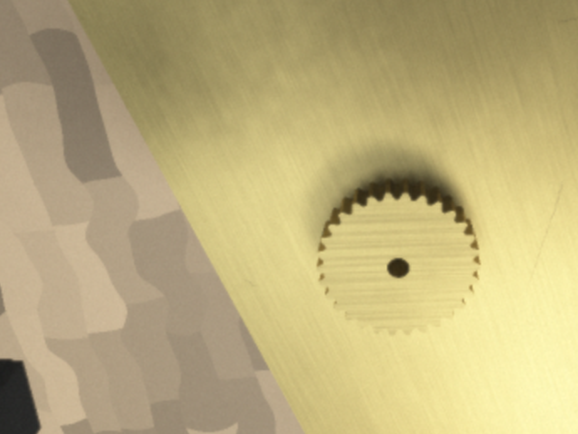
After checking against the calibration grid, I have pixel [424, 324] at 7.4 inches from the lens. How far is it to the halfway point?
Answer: 3.7 inches
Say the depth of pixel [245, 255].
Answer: 7.8 inches
